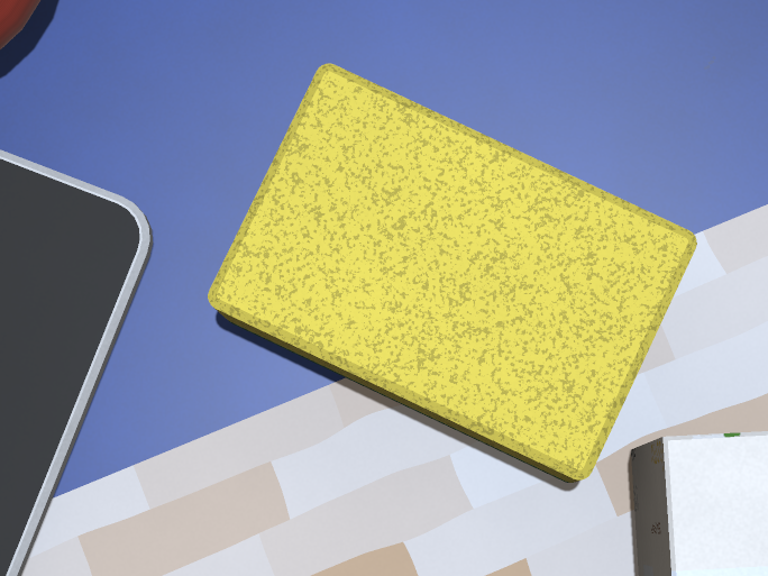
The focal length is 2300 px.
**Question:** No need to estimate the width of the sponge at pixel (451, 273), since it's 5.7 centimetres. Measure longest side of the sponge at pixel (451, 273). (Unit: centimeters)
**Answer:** 8.6 centimetres

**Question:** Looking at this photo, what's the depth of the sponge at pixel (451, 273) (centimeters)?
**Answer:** 46.8 centimetres

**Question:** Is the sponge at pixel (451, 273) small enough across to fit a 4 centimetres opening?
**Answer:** no

